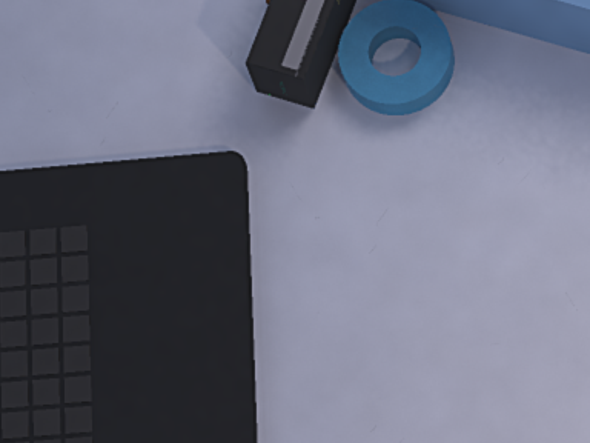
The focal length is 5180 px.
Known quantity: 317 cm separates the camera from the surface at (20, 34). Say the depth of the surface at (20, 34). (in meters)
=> No need to estimate: it's 3.17 metres.
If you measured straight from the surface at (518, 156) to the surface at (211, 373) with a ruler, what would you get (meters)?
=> 0.23 metres
